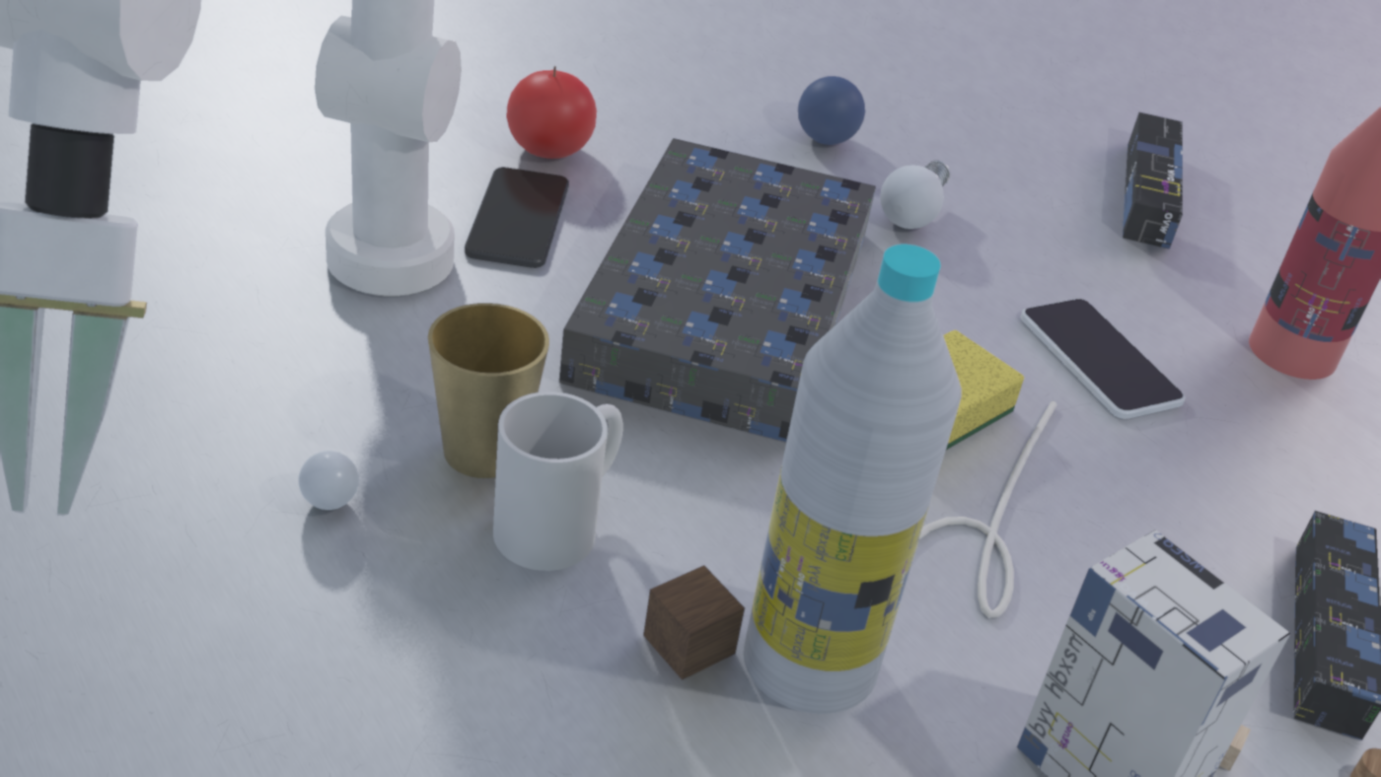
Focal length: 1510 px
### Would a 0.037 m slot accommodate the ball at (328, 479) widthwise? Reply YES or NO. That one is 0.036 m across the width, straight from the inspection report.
YES

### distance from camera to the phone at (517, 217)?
Approx. 1.233 m

